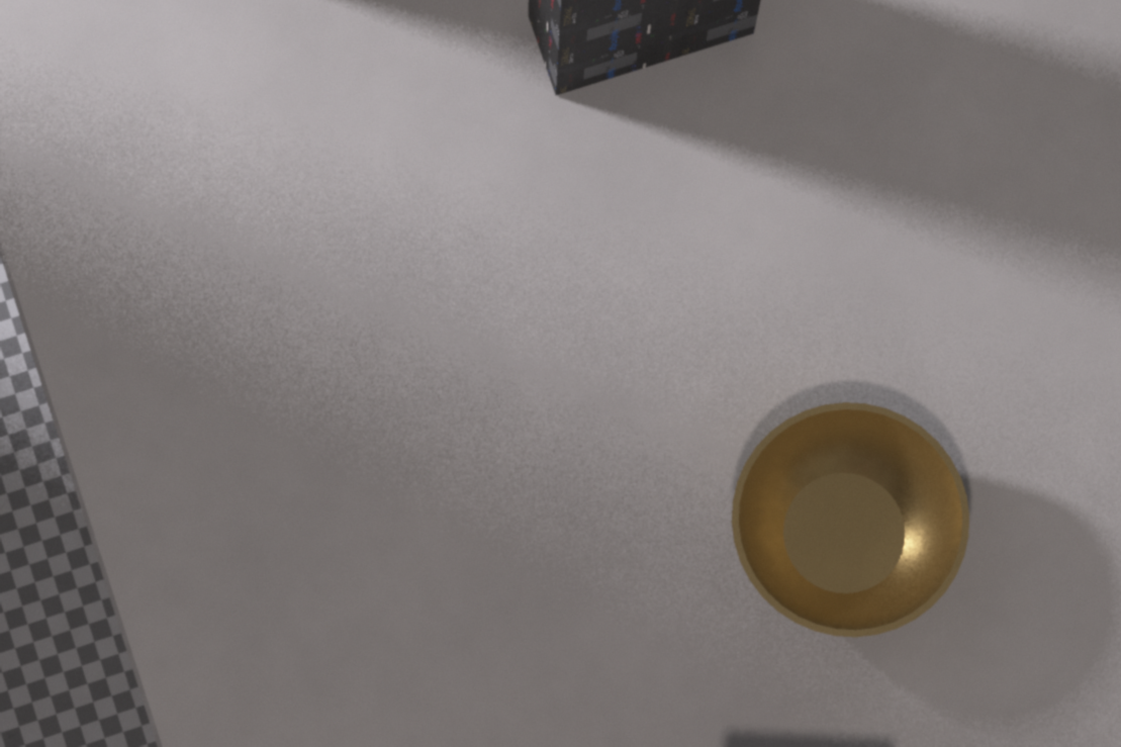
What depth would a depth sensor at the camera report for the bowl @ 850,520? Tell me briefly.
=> The depth is 1.76 metres.
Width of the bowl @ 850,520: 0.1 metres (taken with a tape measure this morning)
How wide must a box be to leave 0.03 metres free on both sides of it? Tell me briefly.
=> It works out to 0.16 metres.
